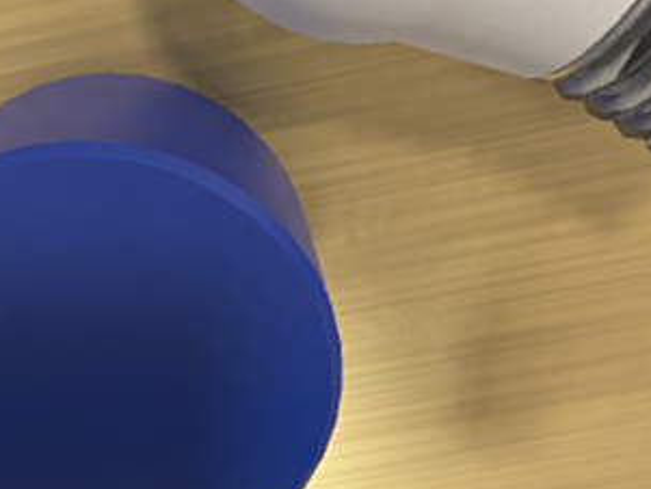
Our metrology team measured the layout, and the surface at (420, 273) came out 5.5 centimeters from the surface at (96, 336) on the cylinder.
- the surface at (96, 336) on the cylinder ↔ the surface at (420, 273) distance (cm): 5.5
